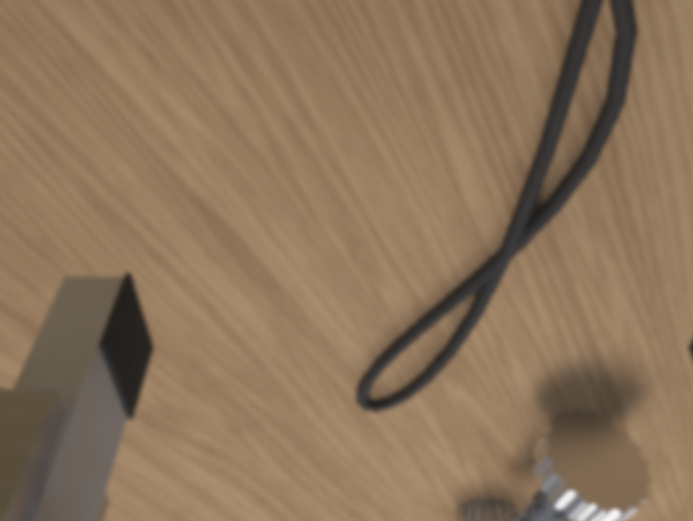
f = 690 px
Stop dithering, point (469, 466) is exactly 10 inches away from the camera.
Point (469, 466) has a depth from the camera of 10 inches.
